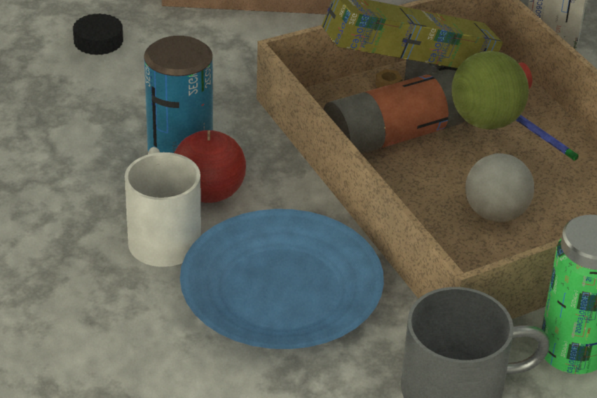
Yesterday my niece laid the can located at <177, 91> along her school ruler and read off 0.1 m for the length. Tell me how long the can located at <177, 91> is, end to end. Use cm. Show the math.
True size ≈ 10.0 cm (your figure)
No estimate is needed, so the answer is 10.0 cm.
